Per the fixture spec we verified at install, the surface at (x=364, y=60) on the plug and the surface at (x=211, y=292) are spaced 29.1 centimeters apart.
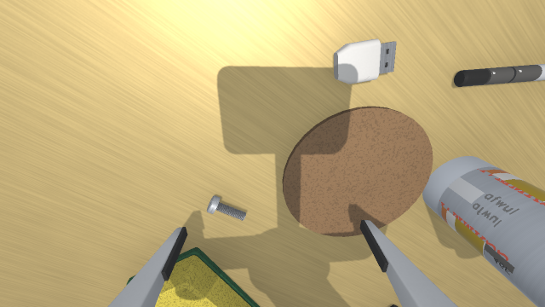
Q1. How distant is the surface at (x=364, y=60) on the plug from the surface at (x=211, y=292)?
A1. 29.1 centimeters

